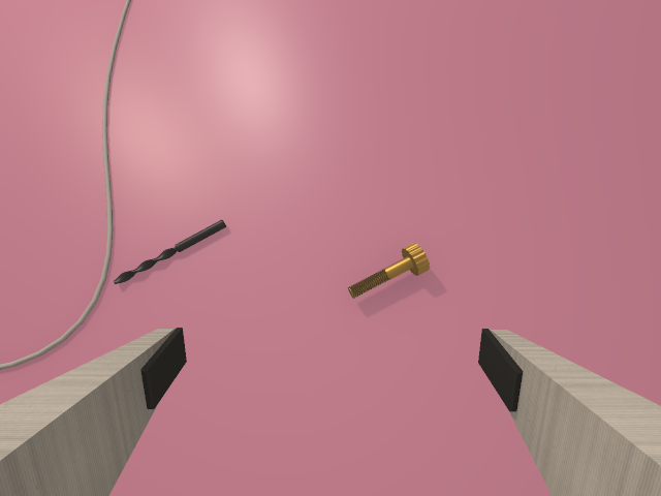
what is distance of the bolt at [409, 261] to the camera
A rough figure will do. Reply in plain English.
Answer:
The distance from the camera to the bolt at [409, 261] is 23 cm.
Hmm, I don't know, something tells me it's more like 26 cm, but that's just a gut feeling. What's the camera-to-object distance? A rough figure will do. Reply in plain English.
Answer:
In camera coordinates, the bolt at [409, 261] has a depth of 23 cm.
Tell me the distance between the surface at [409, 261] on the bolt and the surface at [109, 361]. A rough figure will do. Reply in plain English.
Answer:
In the real scene, the surface at [409, 261] on the bolt and the surface at [109, 361] are separated by 17 cm, point to point.
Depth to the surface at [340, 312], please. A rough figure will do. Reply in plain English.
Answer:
The depth at the surface at [340, 312] is 23 cm.
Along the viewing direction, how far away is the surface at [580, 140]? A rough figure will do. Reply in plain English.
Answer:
The depth at the surface at [580, 140] is 27 cm.
